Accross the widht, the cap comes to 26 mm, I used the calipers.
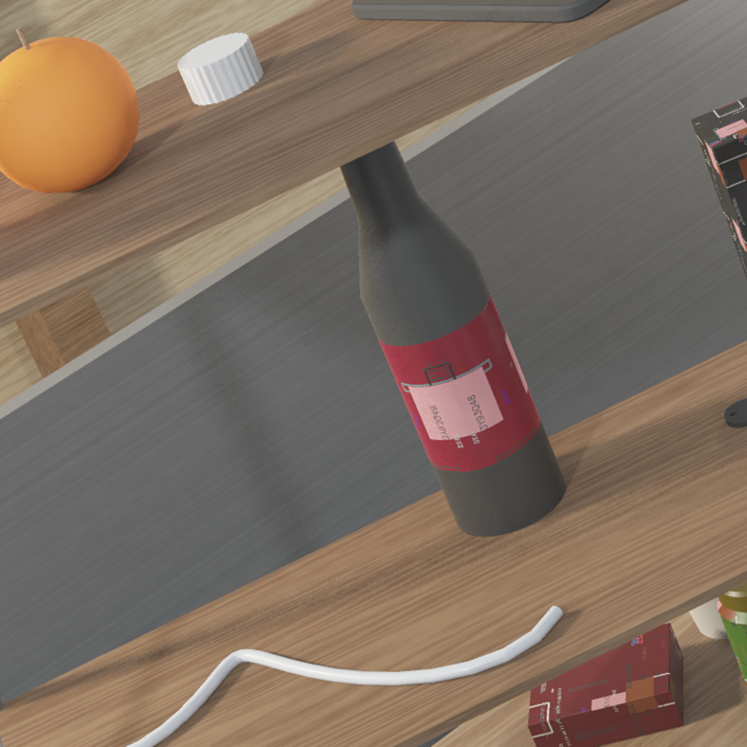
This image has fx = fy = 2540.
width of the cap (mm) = 26
